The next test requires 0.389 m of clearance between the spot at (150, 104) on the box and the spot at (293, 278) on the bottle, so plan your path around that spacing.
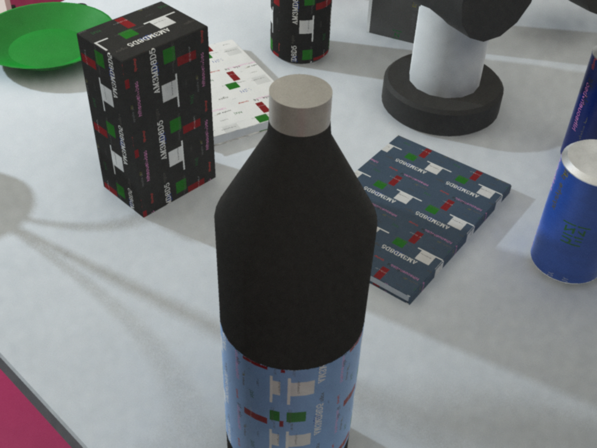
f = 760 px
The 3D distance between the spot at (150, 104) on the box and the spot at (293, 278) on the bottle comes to 0.357 m.
